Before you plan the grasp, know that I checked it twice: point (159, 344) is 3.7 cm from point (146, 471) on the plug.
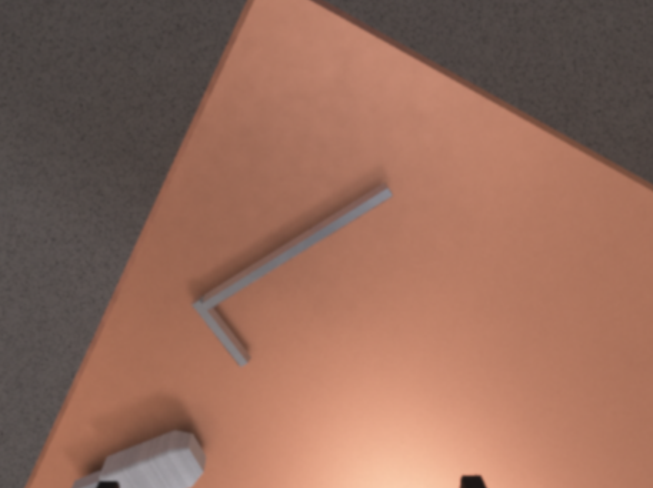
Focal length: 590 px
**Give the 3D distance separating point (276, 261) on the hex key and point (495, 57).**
56.3 cm.

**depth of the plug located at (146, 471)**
16.7 cm.

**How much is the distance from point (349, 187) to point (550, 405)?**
9.2 cm.

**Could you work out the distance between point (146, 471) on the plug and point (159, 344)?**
3.7 cm.

